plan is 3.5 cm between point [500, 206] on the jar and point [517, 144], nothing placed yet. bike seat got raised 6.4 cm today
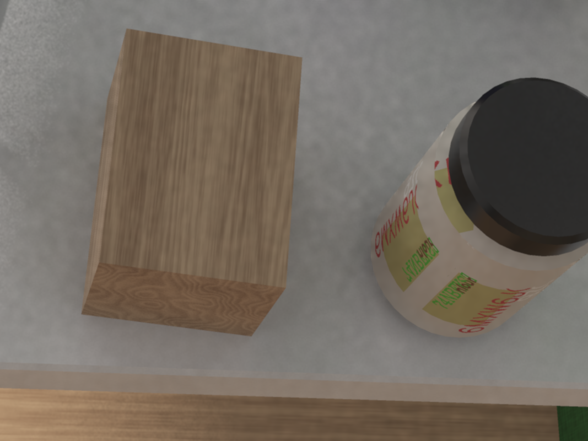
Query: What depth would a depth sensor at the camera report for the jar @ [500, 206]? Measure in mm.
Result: The depth is 489 millimeters.
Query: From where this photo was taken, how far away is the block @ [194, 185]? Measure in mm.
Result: Approximately 519 millimeters.
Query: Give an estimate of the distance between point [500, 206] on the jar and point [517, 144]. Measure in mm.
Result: Looks like 23 millimeters.
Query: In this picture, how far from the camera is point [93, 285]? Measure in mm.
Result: Point [93, 285] sits about 525 millimeters away.
